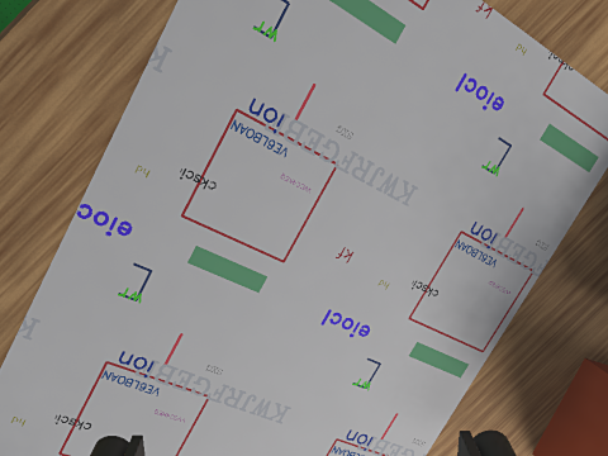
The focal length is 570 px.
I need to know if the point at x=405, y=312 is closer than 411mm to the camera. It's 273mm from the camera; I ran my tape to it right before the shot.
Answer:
yes
